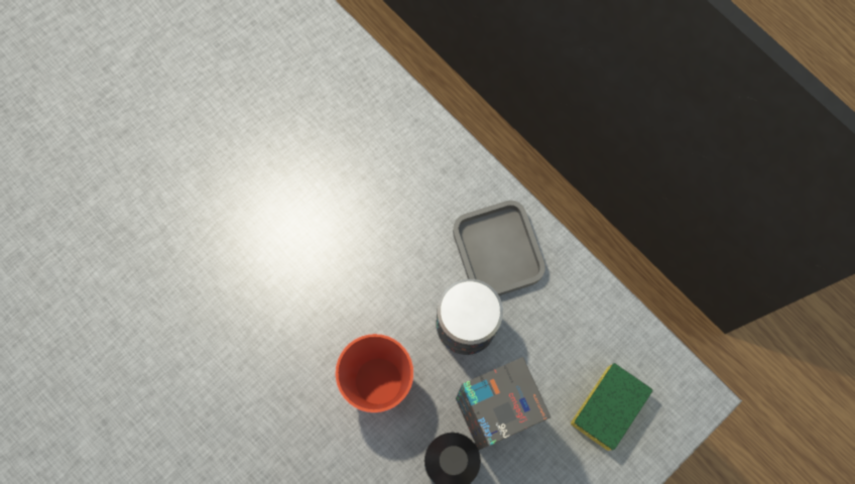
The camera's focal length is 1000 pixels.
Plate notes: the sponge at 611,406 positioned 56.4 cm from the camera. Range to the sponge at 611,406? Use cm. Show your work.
Distance ≈ 56.4 cm (given)
Answer: 56.4 cm
